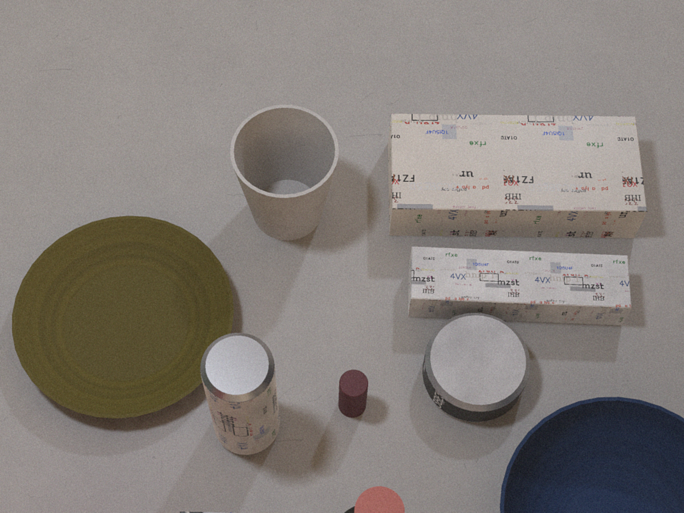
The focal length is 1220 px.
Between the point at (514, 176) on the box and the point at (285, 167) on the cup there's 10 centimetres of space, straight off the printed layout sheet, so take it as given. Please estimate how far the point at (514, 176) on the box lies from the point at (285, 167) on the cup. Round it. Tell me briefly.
According to the information above, 10 centimetres.
